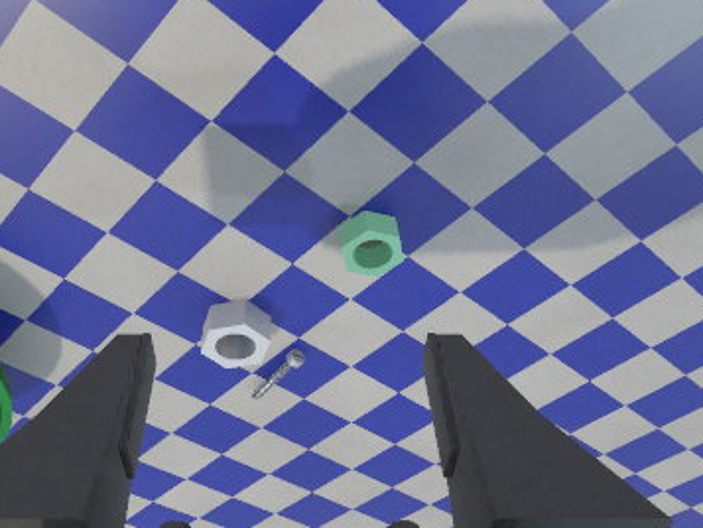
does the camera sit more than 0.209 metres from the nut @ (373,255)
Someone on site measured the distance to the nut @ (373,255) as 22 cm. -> yes
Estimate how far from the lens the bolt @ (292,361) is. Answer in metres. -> 0.251
